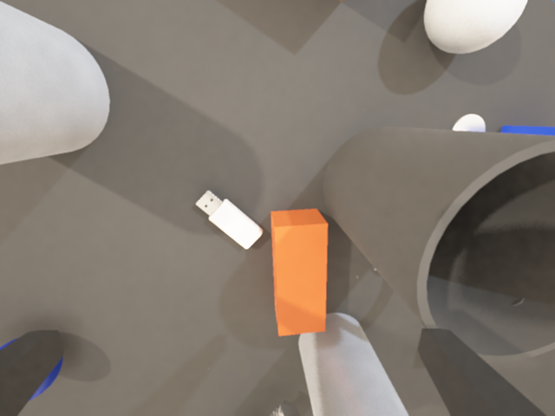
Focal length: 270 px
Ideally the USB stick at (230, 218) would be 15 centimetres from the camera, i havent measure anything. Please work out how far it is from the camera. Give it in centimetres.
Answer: roughly 17.2 centimetres
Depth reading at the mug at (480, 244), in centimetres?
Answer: roughly 13.7 centimetres
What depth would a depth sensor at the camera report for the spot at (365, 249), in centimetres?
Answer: roughly 12.2 centimetres
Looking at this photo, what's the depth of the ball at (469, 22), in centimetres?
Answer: roughly 12.6 centimetres
